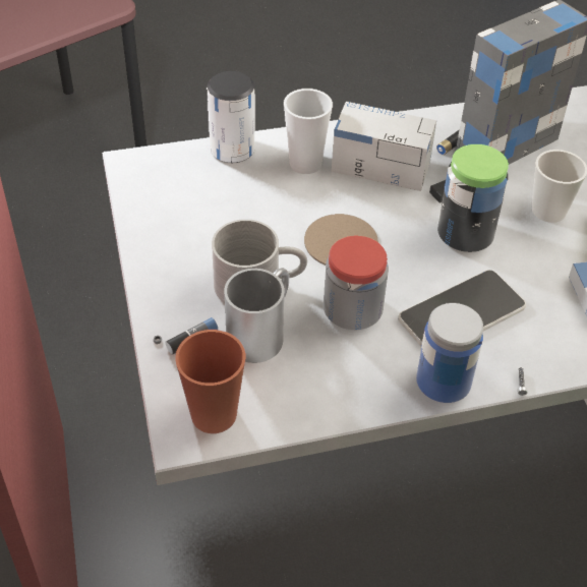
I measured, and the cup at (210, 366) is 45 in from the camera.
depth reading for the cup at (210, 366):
45 in.
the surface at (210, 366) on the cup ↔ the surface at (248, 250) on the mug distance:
9 in.
